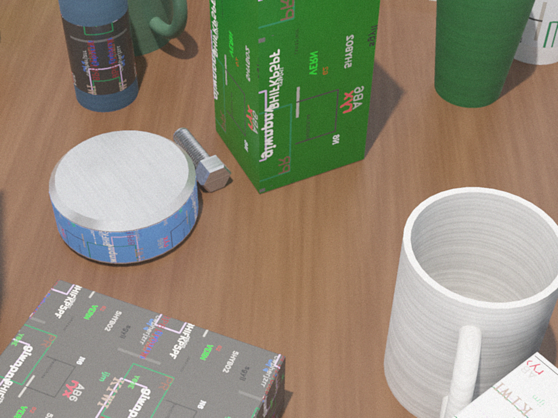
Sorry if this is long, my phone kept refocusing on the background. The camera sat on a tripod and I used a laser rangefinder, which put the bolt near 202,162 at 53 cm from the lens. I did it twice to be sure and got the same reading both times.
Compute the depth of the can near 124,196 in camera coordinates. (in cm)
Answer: 49
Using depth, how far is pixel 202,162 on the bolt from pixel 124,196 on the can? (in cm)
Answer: 6
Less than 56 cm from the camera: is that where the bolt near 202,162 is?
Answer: yes
